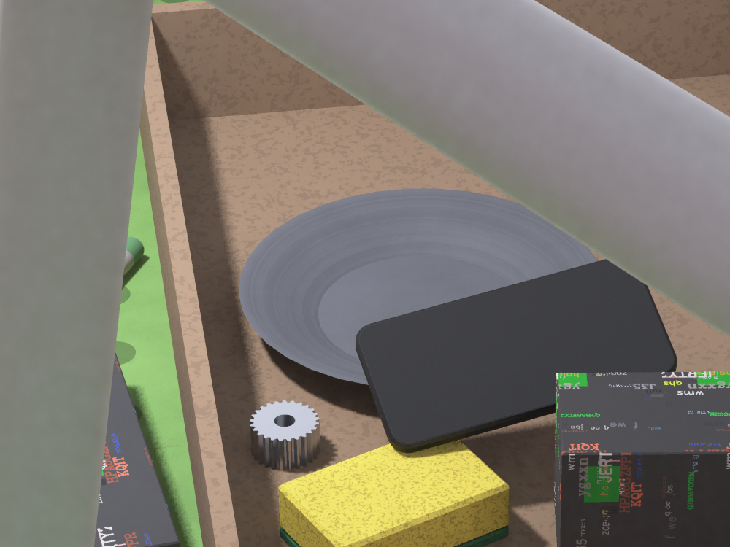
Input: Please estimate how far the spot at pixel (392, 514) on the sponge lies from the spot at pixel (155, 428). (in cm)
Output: ~17.3 centimetres
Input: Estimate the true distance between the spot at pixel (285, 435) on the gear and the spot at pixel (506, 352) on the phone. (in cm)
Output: ~11.8 centimetres
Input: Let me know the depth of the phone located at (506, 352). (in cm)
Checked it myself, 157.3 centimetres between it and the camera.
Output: 157.3 centimetres
